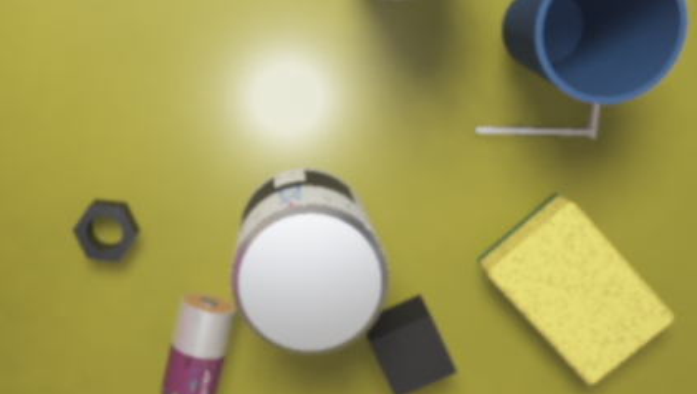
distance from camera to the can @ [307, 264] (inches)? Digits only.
15.7

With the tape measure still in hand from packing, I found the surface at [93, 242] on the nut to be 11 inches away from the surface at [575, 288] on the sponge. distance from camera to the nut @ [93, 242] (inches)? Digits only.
19.6

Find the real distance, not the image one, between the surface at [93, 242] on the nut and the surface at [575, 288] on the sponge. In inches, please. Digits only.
11

